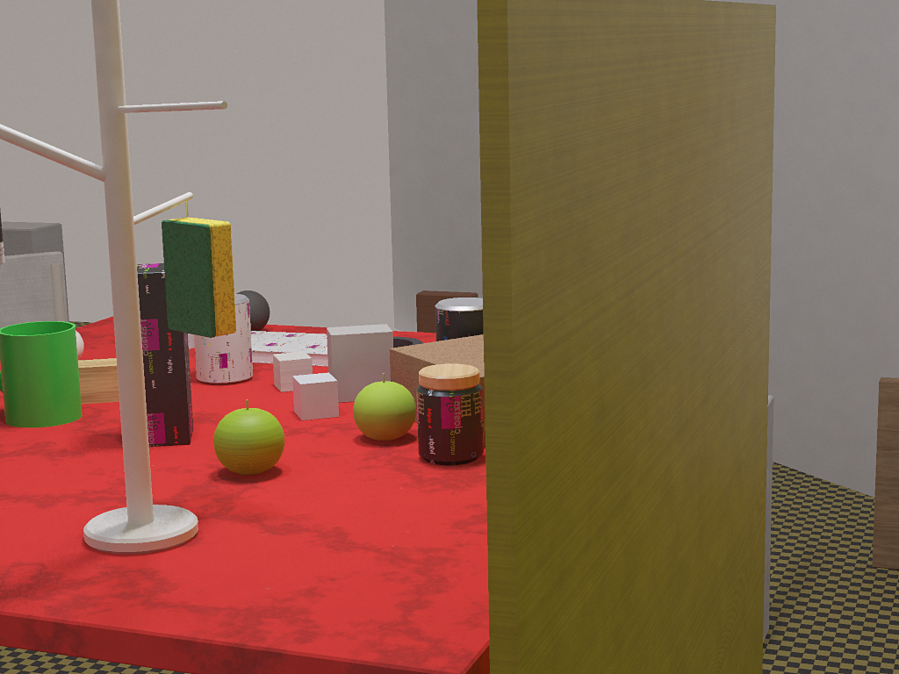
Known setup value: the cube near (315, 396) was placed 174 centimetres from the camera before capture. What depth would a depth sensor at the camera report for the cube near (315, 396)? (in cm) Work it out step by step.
Depth = 174.0 cm, as given
Answer: 174.0 cm
